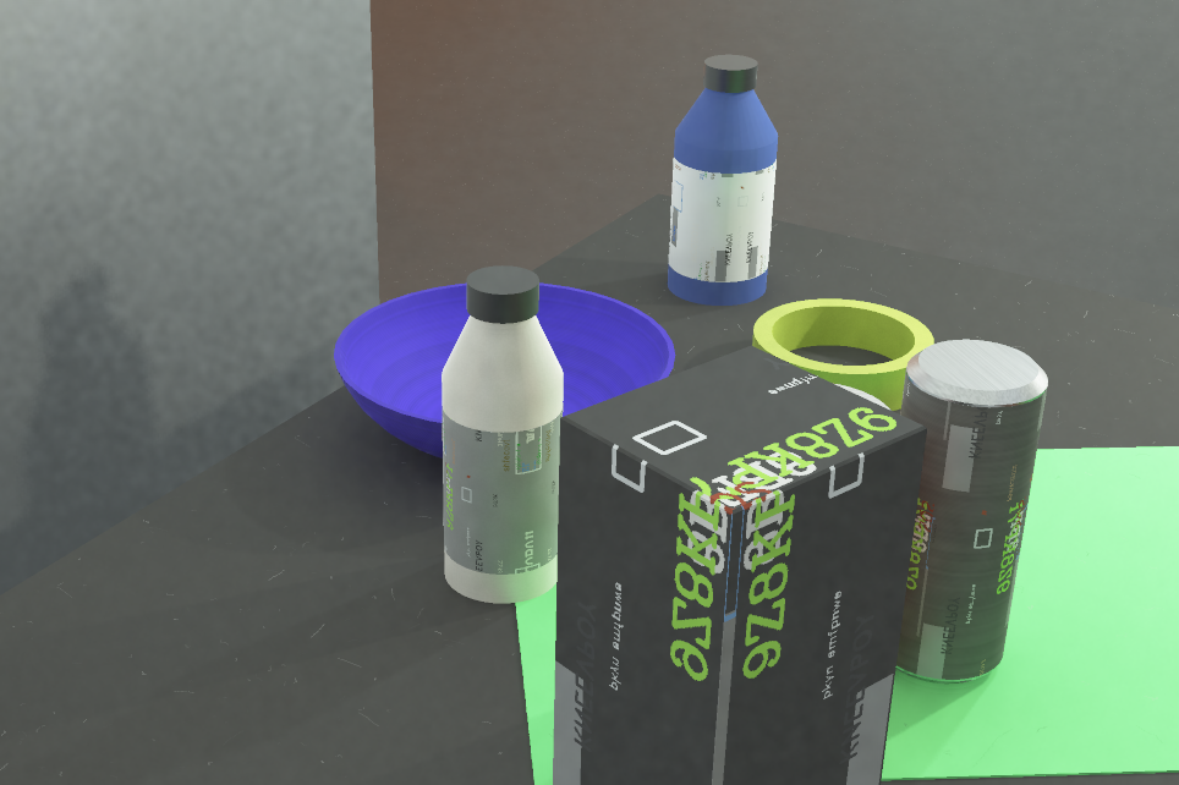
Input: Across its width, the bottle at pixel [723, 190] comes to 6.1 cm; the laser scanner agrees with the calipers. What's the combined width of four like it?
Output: 24.4 cm.
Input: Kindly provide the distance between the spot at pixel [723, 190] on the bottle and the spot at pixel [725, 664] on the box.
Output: Approximately 63.6 cm.
